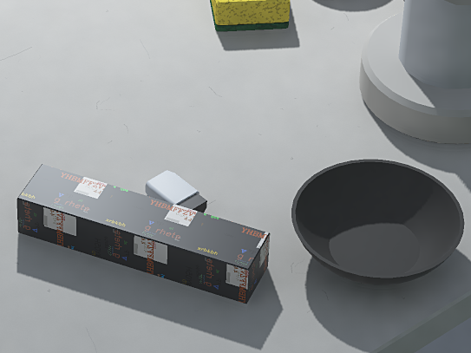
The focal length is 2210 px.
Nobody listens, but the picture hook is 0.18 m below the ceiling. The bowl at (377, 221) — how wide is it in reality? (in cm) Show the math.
Depth ≈ 160.1 cm
Opposite edges: (292, 222), (463, 222)
Size in the image = 463 − 292 = 171 px
Physical size = depth × size in the image / focal length = 160.1 × 171 / 2210 = 12.4 cm
